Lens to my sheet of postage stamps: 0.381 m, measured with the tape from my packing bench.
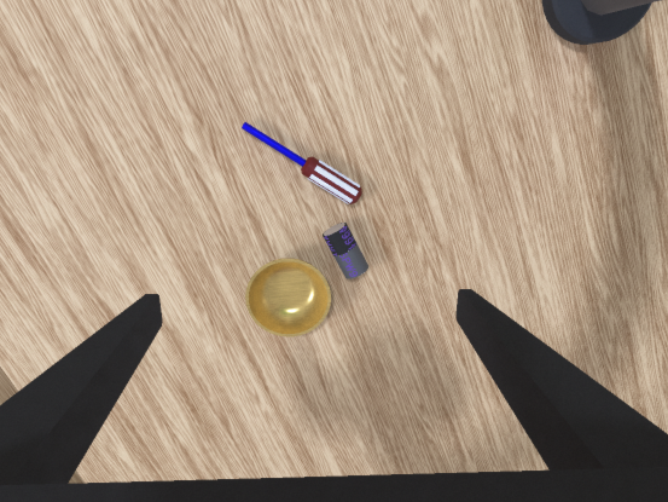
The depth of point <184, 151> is 0.435 m.
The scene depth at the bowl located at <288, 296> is 0.483 m.
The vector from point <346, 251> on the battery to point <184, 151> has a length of 0.177 m.
